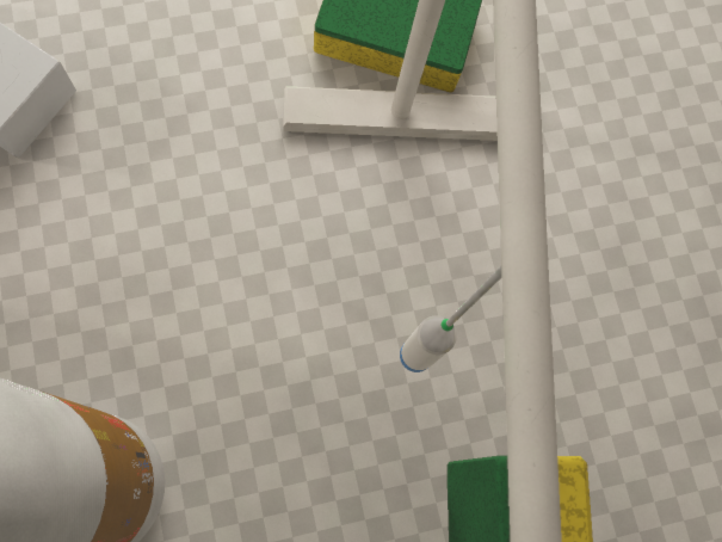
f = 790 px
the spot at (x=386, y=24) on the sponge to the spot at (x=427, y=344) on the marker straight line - 26.3 cm
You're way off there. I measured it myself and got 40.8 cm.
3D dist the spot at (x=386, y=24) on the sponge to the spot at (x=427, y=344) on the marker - 40.8 cm
